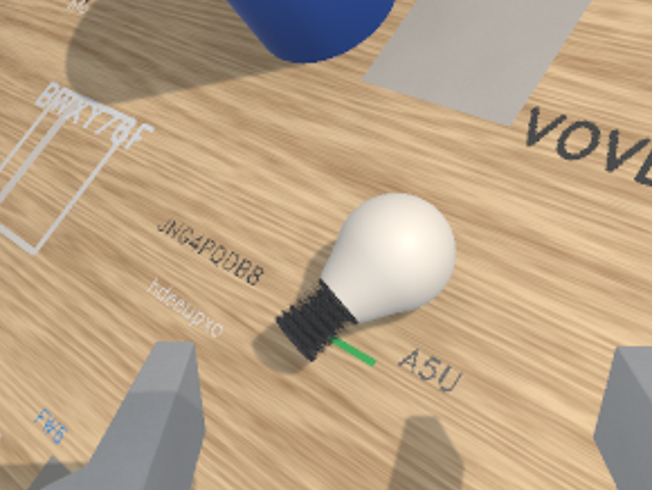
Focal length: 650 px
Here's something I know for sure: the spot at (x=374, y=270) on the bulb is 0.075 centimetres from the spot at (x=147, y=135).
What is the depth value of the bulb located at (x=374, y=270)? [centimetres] 16.6 centimetres.
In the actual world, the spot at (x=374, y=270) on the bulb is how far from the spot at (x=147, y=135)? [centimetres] It looks closer to 13.9 centimetres, so I'd double-check that 0.075 centimetres.
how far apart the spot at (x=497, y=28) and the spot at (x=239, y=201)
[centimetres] 10.5 centimetres.
